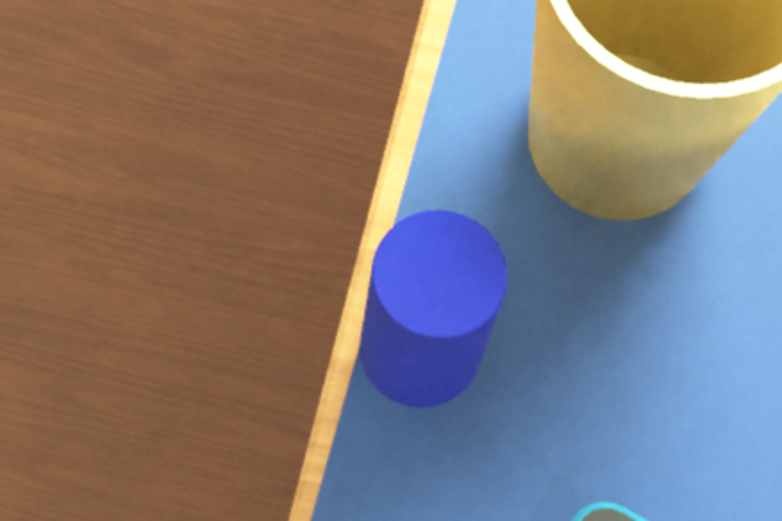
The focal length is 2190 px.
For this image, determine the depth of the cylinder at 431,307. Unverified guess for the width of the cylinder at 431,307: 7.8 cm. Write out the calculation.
Real size ~ 3.3 cm
Endpoints: (368, 288), (492, 329)
Size in pixels = sqrt((492 - 368)**2 + (329 - 288)**2) = 131 px
Depth = focal length * real size / size in pixels = 2190 * 3.3 / 131 = 55.2 cm
